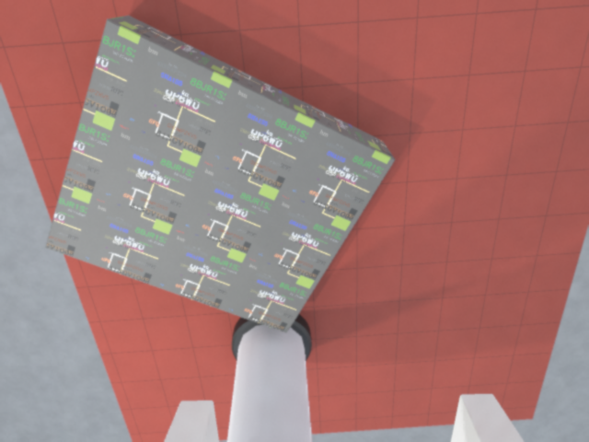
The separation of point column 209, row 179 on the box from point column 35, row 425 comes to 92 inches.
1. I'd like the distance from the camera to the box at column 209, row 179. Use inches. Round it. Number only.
18
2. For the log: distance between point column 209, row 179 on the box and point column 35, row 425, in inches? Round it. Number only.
92
